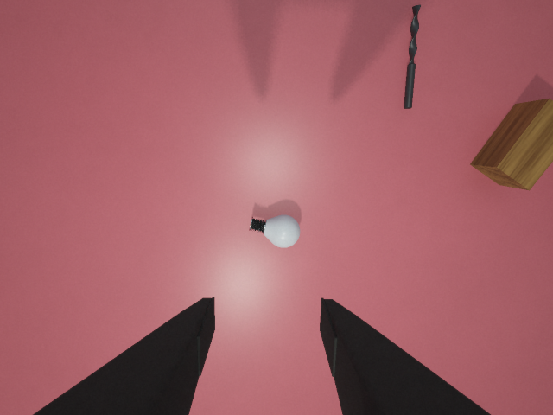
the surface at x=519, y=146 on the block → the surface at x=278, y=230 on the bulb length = 8.5 inches
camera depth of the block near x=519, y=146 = 9.6 inches
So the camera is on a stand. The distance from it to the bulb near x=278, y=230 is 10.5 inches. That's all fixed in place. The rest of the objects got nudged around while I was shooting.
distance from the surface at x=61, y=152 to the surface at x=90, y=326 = 7.3 inches
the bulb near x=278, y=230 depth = 10.5 inches
